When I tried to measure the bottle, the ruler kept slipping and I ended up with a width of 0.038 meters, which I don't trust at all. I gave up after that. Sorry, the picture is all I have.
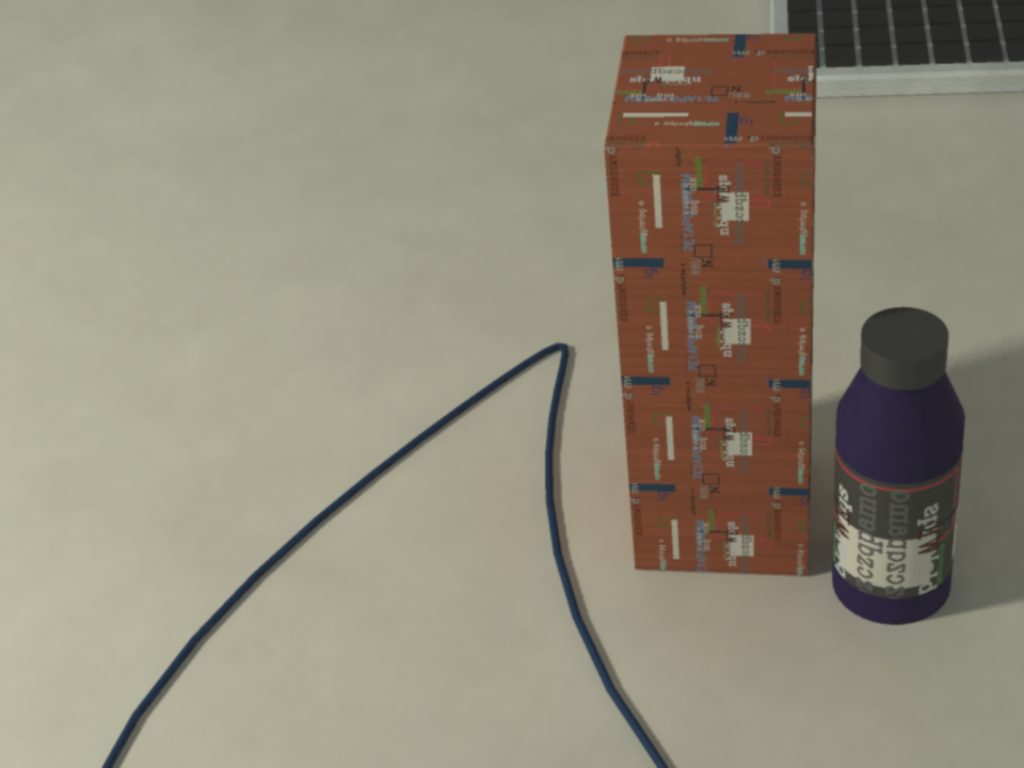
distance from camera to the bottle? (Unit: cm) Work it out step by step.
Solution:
True size ≈ 4.5 cm
Opposite edges: (834, 462), (960, 469)
Apparent size = √((960 - 834)² + (469 - 462)²) = 126 px
Focal length ≈ 1870 px
Distance = focal length × true size / apparent size = 1870 × 4.5 / 126 = 66.8 cm
